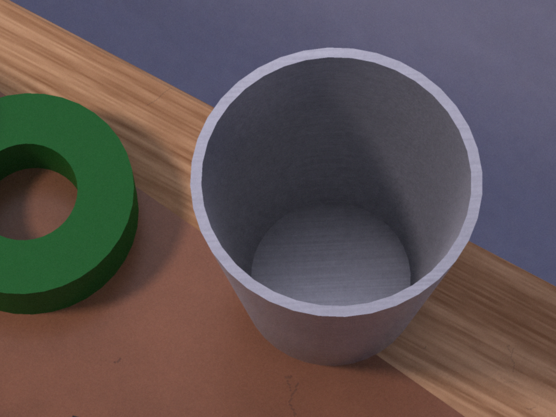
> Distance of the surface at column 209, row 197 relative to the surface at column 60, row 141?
approximately 0.081 m
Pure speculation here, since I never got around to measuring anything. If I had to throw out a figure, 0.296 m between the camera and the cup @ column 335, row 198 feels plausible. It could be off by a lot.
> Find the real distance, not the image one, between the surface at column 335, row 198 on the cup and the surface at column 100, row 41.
approximately 0.74 m
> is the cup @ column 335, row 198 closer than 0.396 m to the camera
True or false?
false
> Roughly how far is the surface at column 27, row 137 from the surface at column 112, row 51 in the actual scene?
approximately 0.733 m
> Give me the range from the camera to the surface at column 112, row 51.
approximately 1.304 m
